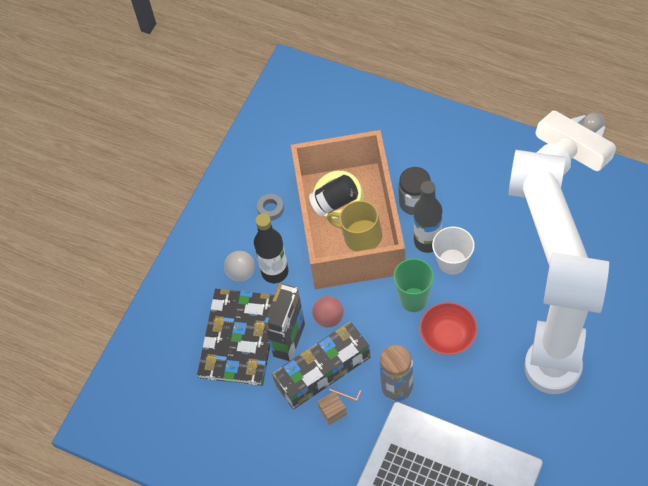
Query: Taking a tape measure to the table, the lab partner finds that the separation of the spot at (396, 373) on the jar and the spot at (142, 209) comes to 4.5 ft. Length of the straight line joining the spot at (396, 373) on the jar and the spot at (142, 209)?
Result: 4.5 ft.
